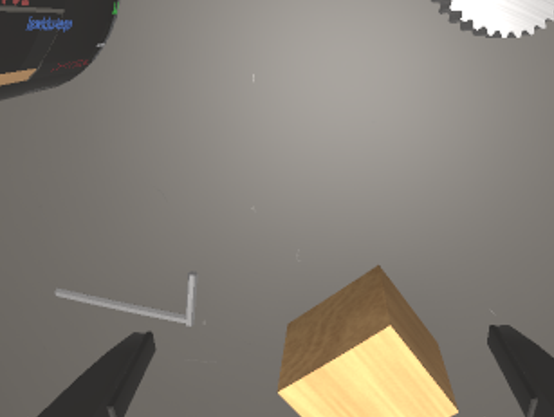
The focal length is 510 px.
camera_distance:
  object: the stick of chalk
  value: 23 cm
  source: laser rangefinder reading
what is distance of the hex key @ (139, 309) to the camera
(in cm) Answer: 19
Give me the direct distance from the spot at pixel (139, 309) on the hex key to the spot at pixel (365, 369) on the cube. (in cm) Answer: 9
